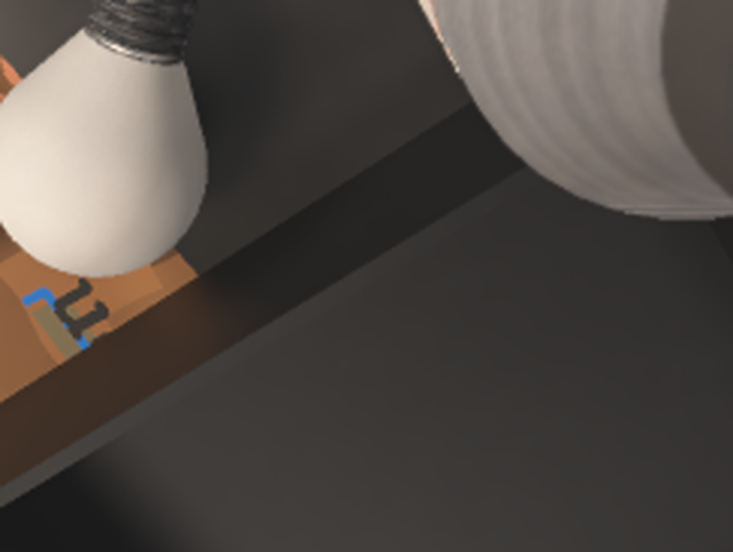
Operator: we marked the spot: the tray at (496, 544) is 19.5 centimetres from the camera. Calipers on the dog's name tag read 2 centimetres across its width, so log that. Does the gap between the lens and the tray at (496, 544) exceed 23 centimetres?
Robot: nope
